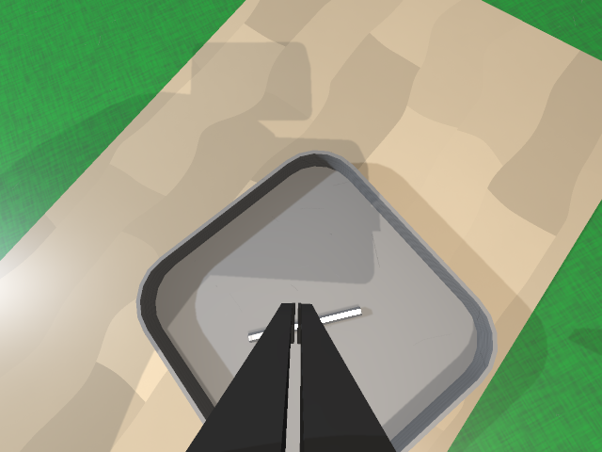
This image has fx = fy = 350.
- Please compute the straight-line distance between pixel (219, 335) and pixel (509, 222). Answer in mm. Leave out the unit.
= 181
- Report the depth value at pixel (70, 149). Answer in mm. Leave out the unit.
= 235
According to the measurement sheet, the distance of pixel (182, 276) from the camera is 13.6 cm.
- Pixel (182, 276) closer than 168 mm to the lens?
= Yes
